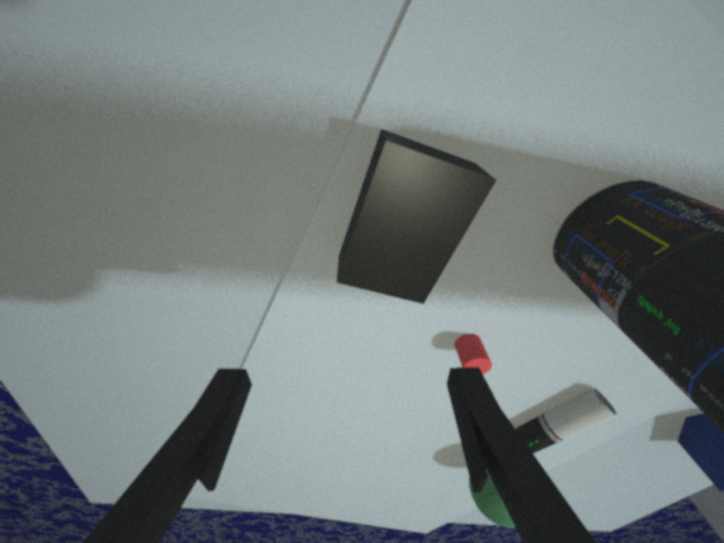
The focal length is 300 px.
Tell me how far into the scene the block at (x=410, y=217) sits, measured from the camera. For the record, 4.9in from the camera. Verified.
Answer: According to the information above, 4.9in.
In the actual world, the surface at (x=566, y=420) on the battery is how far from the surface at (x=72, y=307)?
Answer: I get 14.1in.
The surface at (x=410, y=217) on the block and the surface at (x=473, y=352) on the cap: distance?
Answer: Straight line: 4.3in.
